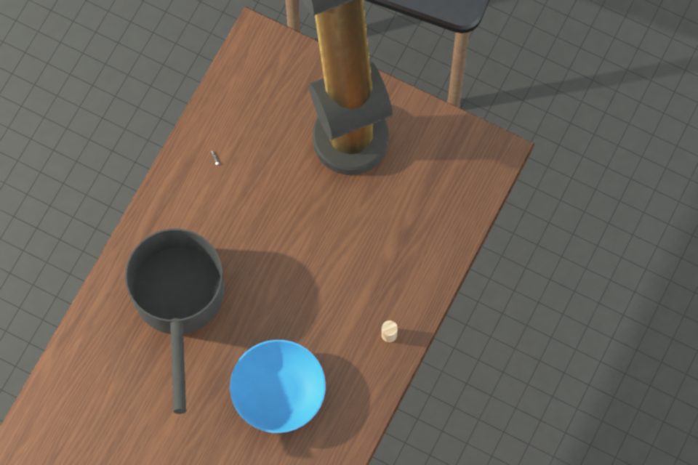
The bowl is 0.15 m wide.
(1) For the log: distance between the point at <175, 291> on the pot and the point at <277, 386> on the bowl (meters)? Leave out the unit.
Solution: 0.23
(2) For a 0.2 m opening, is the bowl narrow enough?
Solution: yes
